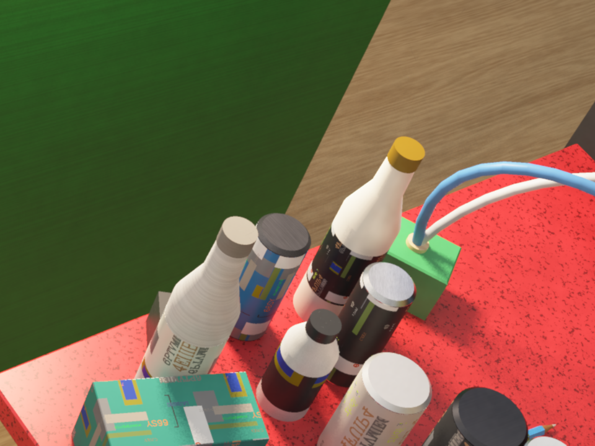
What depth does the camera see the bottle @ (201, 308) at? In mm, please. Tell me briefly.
Somewhere near 1188 mm.

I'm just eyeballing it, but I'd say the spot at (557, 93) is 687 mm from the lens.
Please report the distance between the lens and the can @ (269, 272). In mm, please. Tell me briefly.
Its depth is about 1315 mm.

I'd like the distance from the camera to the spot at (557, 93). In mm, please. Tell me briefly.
That's 3120 mm.

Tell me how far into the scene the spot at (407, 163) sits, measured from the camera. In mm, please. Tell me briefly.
It's roughly 1292 mm from the lens.

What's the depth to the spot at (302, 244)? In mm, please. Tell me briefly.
Roughly 1310 mm from the viewpoint.

